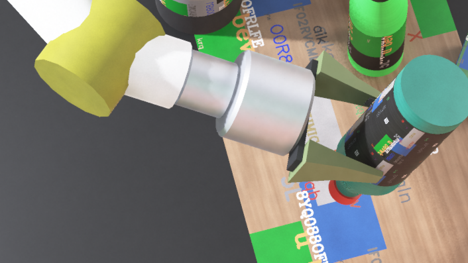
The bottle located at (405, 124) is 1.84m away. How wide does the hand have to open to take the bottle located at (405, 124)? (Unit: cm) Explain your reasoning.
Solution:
Depth = 184.0 cm (from the question)
Endpoints: (369, 107), (423, 160)
Size in the image = sqrt((423 - 369)**2 + (160 - 107)**2) = 76 px
Focal length ~ 1960 px
True size = depth * size in the image / focal length = 184.0 * 76 / 1960 = 7.1 cm
